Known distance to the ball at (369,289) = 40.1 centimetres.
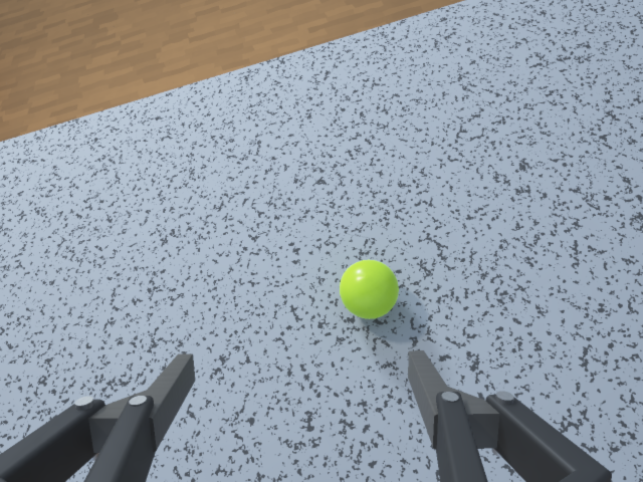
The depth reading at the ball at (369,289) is 40.1 centimetres.
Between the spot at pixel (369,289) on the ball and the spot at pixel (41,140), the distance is 58.9 centimetres.
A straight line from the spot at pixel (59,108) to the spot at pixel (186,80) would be 80.2 centimetres long.
